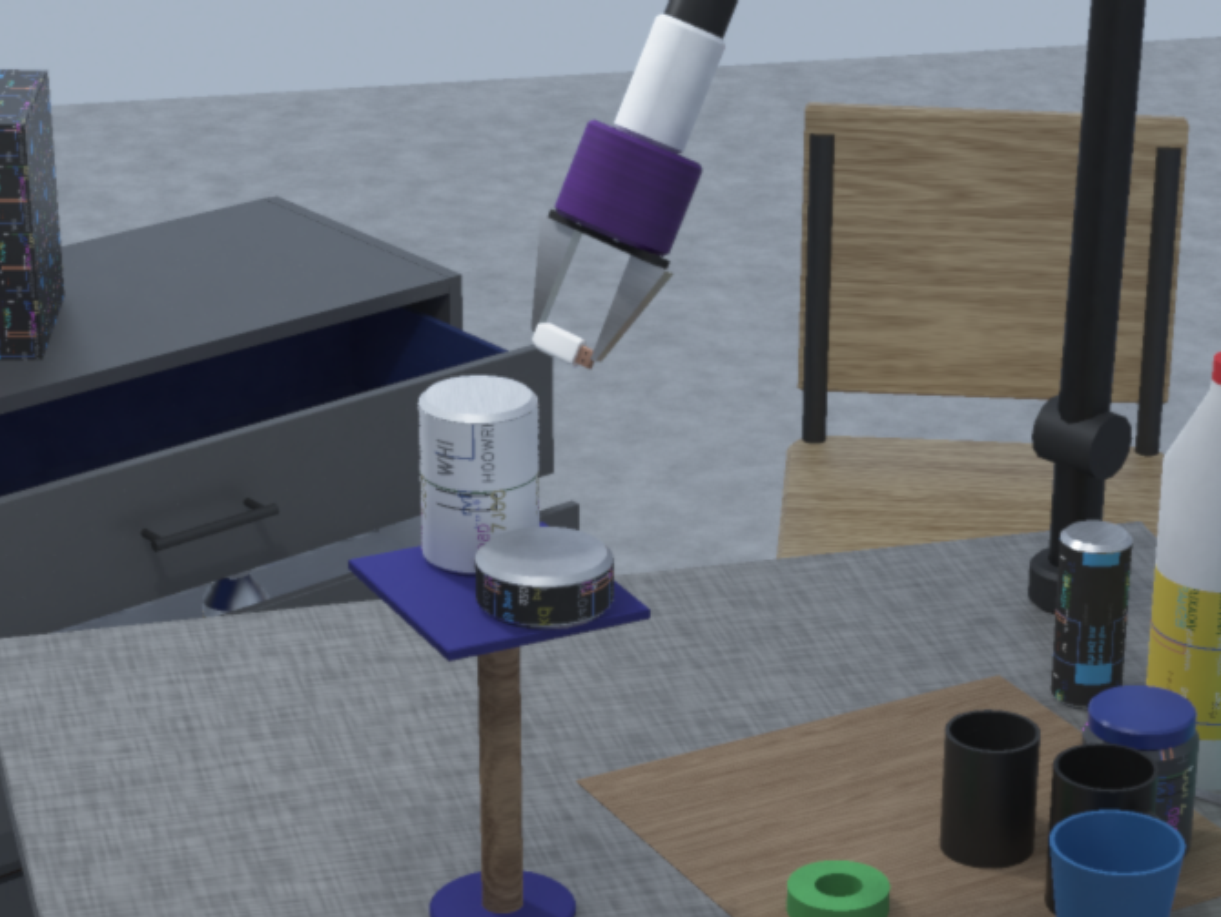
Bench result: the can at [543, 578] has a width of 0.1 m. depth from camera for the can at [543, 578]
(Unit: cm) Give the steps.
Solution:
Physical span ≈ 10.0 cm (as stated)
Endpoints: (476, 577), (613, 577)
Span in pixels = 613 - 476 = 137 px
Focal length ≈ 3570 px
Distance from the camera = focal length · physical span / span in pixels = 3570 · 10.0 / 137 = 260.6 cm
